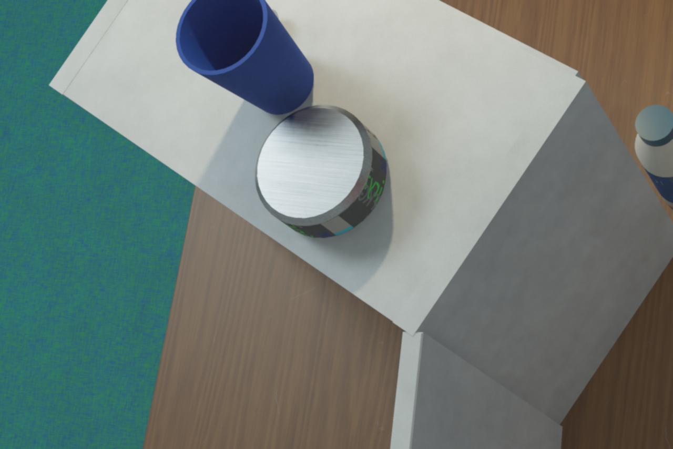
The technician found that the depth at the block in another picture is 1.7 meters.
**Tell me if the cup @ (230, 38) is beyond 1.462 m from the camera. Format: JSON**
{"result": false}

